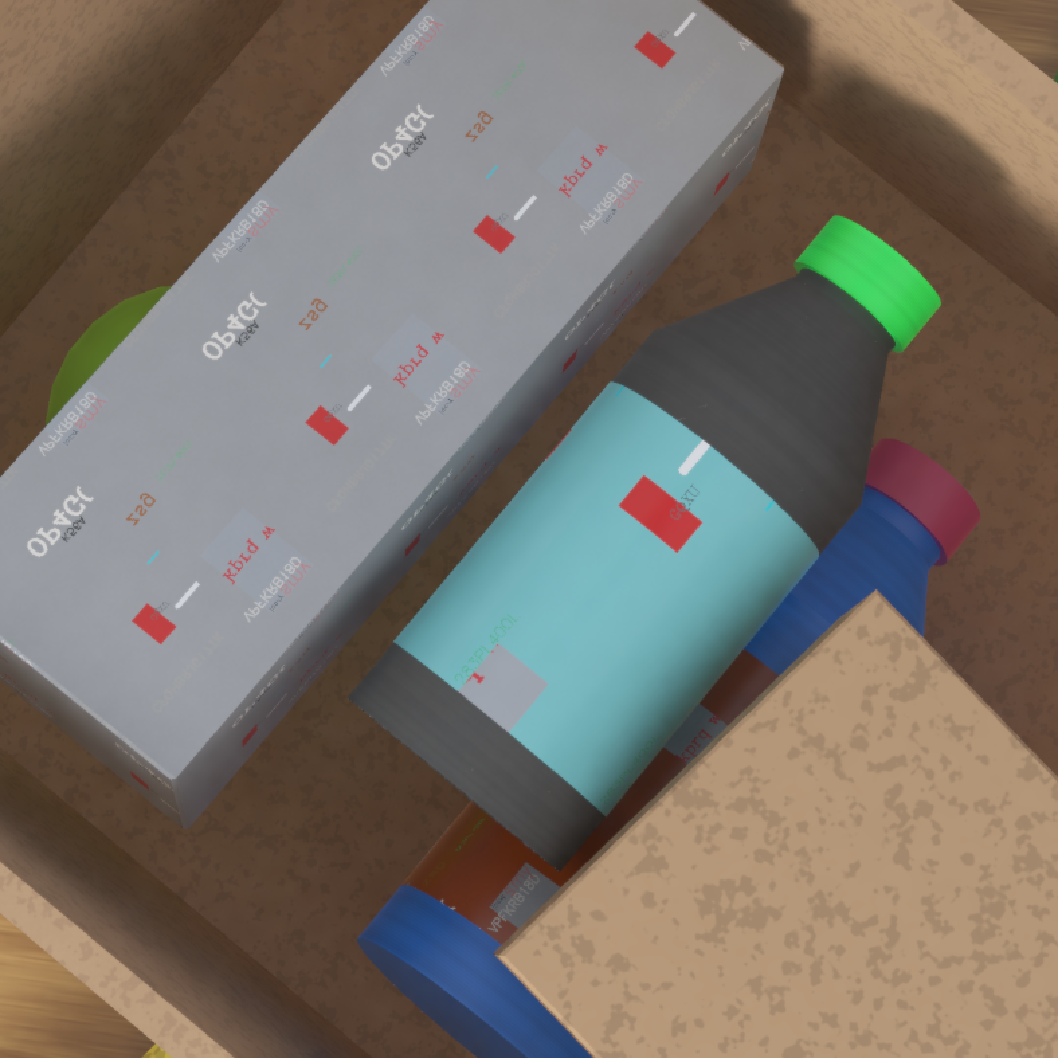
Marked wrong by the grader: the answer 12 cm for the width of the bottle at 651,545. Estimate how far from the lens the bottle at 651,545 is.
about 73.9 cm

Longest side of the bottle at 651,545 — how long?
about 14.5 cm

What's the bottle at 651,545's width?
about 5.7 cm

